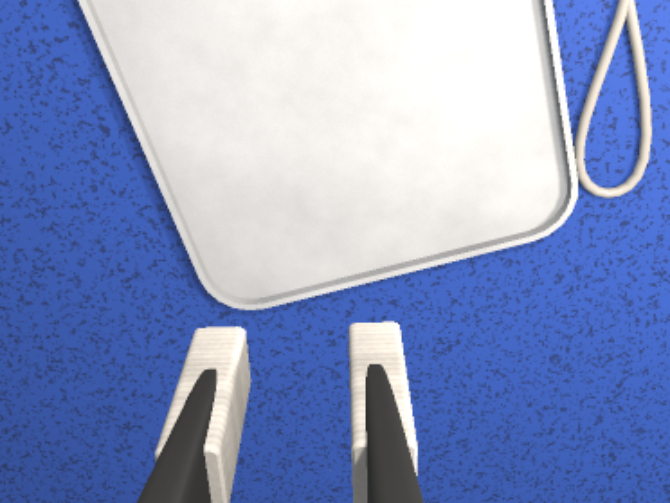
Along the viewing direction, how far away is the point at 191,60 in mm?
409 mm
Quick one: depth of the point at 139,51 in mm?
406 mm
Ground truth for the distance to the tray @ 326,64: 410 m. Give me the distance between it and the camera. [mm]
410 m can't be right. It looks like about 411 mm.
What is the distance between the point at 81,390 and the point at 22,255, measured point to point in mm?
118 mm
